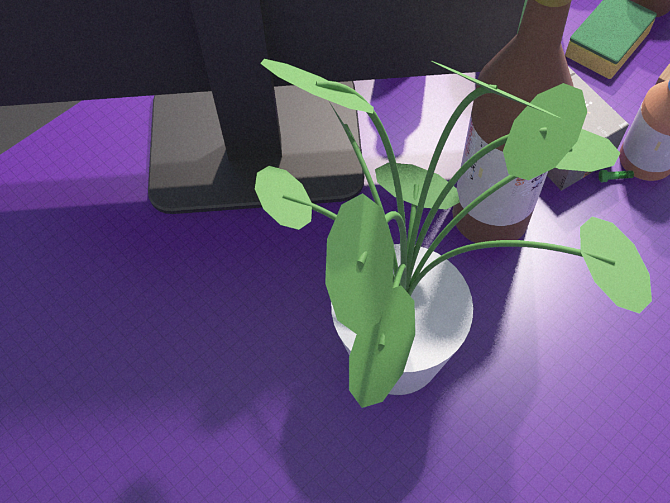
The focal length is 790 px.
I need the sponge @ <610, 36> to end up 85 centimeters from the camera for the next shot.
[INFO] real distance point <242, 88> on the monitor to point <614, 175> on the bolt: 37.8 centimeters
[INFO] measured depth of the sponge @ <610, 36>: 85.1 centimeters
